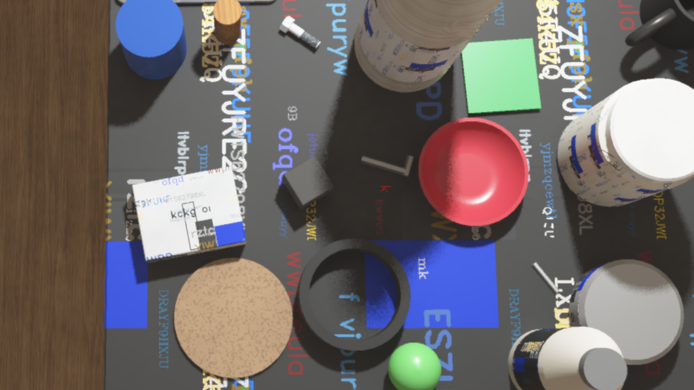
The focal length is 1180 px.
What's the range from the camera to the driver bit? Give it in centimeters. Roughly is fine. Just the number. 100
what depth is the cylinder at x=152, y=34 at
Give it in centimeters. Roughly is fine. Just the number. 97
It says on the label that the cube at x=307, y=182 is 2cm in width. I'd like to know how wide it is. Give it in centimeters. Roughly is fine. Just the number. 2
